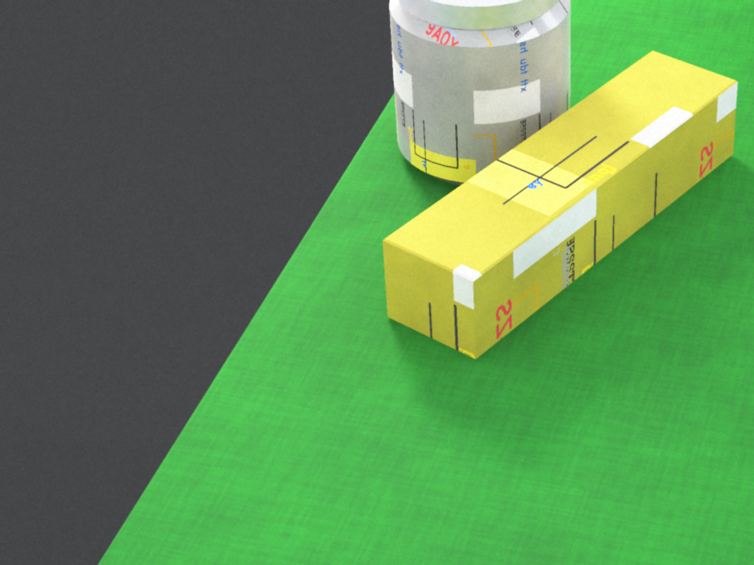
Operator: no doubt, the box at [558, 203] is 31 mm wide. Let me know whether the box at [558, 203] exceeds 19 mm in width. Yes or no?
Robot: Yes.
